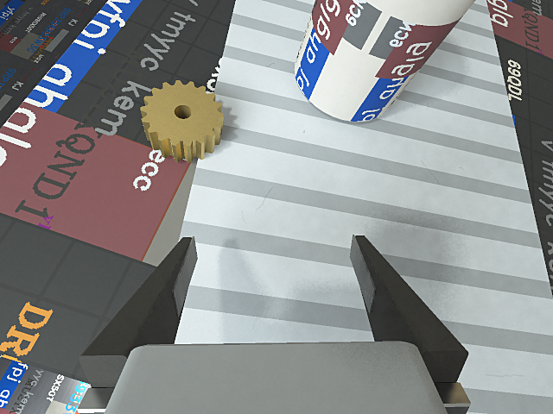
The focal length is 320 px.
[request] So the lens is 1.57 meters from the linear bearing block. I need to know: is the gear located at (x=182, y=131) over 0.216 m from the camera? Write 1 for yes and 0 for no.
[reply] 0
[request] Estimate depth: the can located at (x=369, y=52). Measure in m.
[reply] Looks like 0.164 m.
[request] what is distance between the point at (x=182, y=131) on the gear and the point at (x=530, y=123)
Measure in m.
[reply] I'd say 0.272 m.
